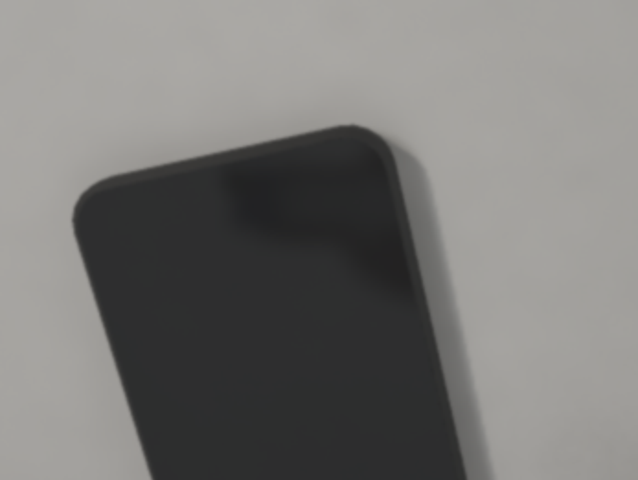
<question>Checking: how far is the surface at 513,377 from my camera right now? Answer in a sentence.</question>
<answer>The depth at the surface at 513,377 is 20.9 cm.</answer>
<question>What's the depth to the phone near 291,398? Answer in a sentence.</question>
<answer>The distance between the lens and the phone near 291,398 is 20.8 cm.</answer>
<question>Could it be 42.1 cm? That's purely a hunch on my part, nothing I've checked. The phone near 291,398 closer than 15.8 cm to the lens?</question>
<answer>no</answer>
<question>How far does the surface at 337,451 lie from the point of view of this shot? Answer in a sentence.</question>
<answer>Relative to the camera, the surface at 337,451 sits at a depth of 21 cm.</answer>
